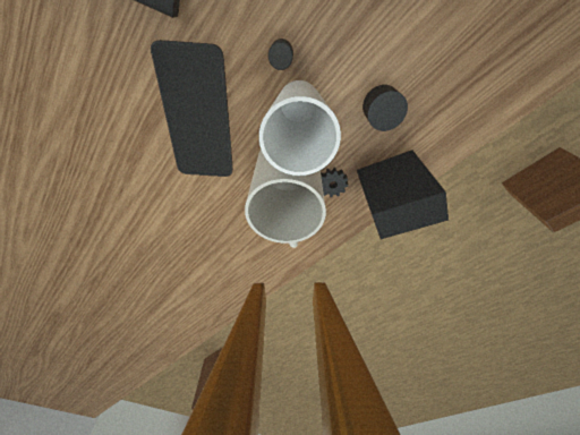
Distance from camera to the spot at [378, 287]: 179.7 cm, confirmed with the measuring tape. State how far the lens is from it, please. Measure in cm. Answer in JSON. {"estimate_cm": 179.7}
